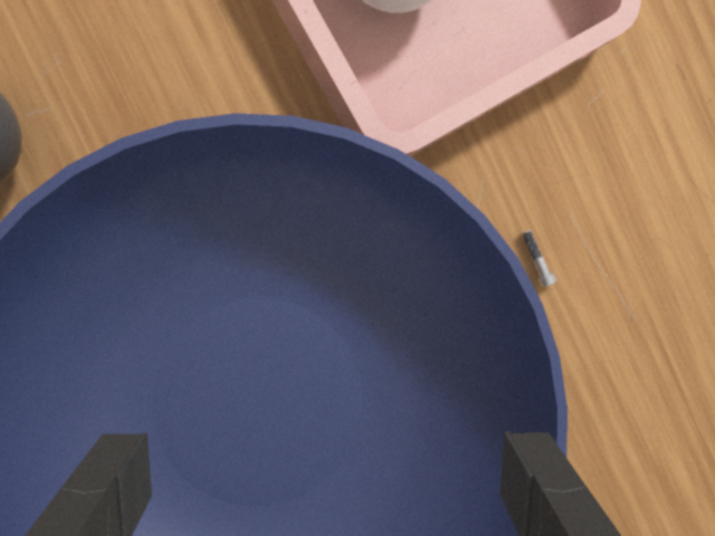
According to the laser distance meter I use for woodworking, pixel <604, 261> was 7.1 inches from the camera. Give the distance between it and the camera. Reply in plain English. The depth is 7.1 inches.
